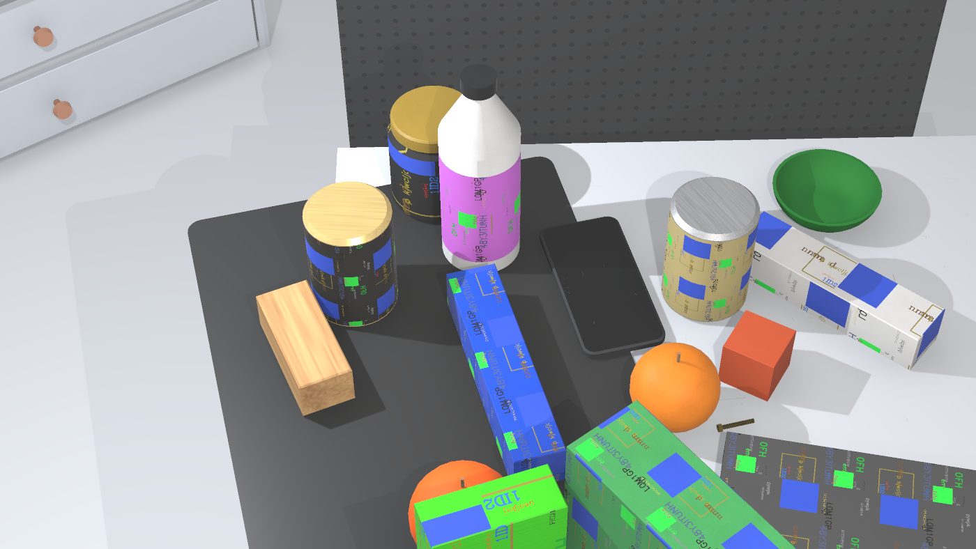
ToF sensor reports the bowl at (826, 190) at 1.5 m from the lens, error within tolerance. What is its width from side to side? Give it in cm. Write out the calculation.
Distance from the camera ≈ 150.0 cm, as given
Edges: (774, 190), (881, 190)
Size in pixels = 881 - 774 = 107 px
Focal length ≈ 1680 px
True size = distance from the camera × size in pixels / focal length = 150.0 × 107 / 1680 = 9.6 cm
